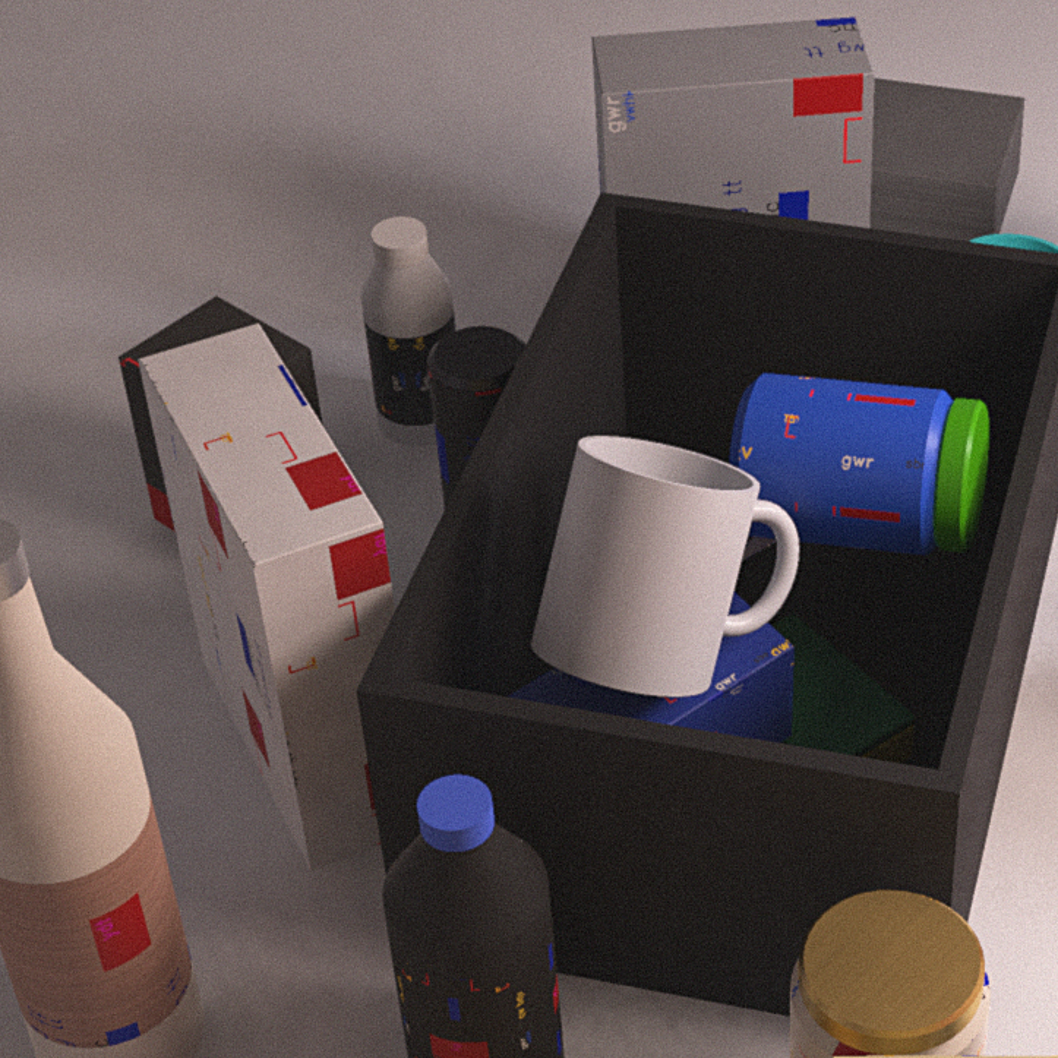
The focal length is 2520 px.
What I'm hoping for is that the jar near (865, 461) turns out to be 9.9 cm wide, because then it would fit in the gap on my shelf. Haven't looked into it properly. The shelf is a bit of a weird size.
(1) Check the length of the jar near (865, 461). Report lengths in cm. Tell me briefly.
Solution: It comes to about 12 cm.
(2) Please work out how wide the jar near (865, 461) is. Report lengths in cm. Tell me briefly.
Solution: Probably around 7.6 cm.
